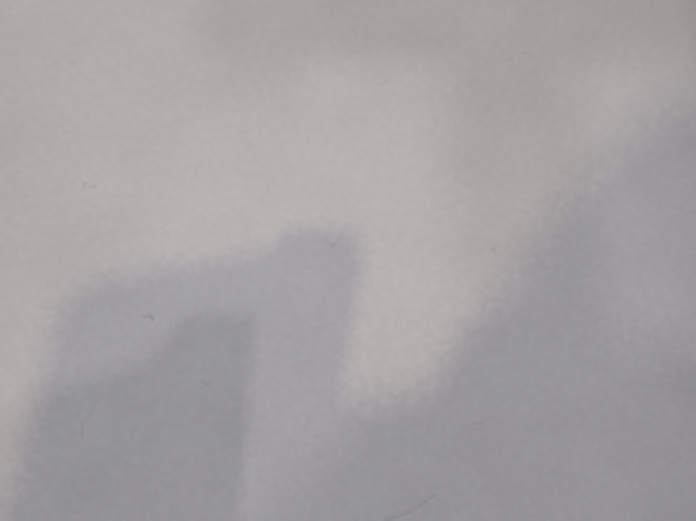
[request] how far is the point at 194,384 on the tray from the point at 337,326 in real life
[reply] That's roughly 2 centimetres.
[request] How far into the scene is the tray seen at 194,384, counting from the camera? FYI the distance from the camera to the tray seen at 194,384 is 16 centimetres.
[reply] It's 16 centimetres.
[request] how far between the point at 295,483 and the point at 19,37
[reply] I get 7 centimetres.
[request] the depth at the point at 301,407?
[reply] 16 centimetres.
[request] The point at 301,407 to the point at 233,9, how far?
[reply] 6 centimetres
